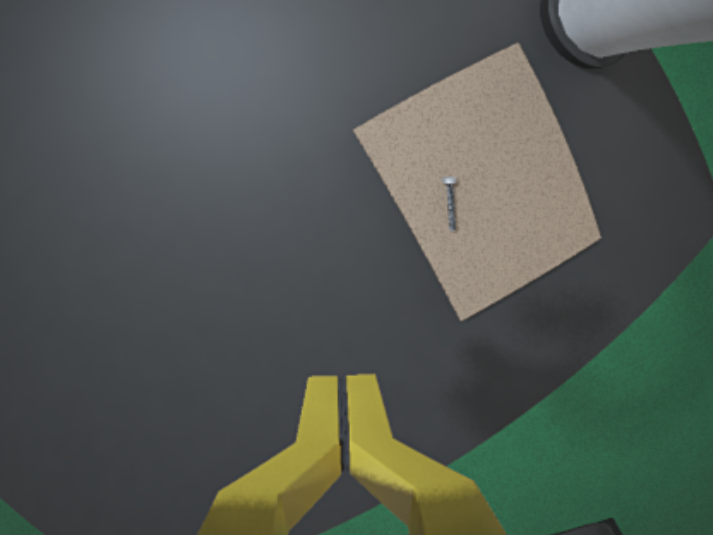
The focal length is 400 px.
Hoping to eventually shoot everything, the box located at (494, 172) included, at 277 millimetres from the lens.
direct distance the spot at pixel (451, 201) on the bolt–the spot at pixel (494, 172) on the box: 43 millimetres.
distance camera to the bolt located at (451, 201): 292 millimetres.
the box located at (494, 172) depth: 293 millimetres.
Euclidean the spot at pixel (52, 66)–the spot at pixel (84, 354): 315 millimetres.
